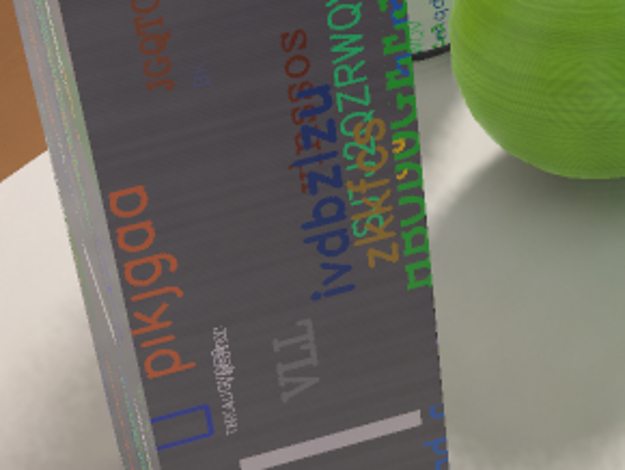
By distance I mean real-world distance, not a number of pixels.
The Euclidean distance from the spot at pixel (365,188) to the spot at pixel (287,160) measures 1.1cm.
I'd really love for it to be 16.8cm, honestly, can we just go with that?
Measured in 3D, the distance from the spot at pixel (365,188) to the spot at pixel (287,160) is 1.1cm.
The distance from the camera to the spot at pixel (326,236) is 22cm.
